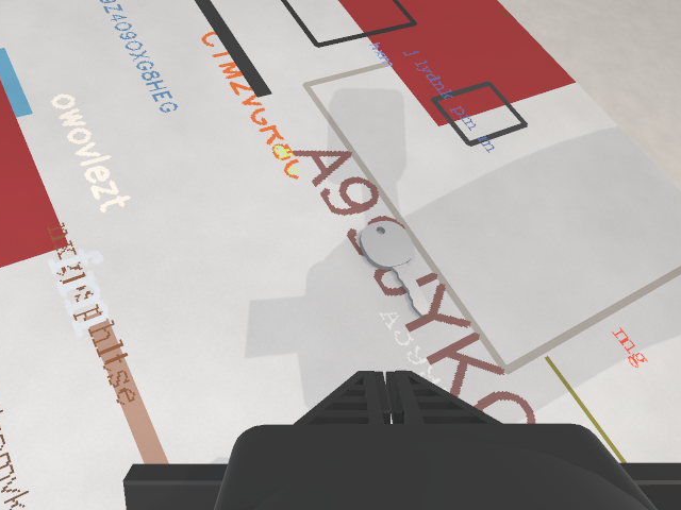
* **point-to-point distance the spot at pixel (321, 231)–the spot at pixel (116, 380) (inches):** 4
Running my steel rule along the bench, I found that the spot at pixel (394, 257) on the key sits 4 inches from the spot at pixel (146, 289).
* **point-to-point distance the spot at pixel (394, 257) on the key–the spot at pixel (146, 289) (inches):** 4
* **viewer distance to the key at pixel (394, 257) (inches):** 10
